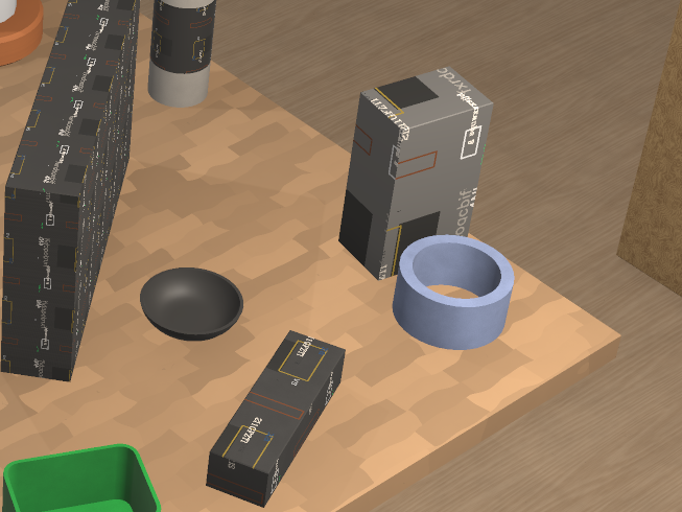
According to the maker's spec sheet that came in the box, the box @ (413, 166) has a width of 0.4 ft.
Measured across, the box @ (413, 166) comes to 0.4 ft.
